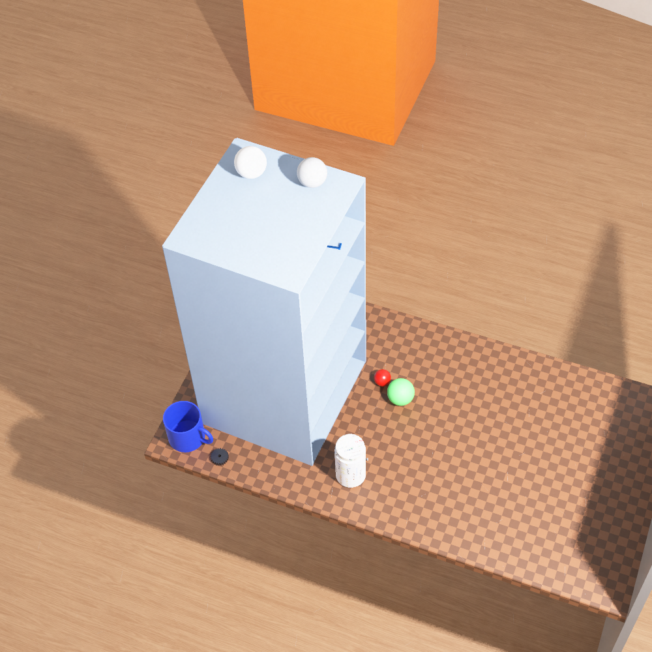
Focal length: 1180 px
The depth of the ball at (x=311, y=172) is 2.39 meters.
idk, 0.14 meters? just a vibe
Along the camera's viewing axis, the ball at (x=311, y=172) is 2.39 meters out.
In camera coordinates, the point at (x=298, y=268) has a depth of 2.32 meters.
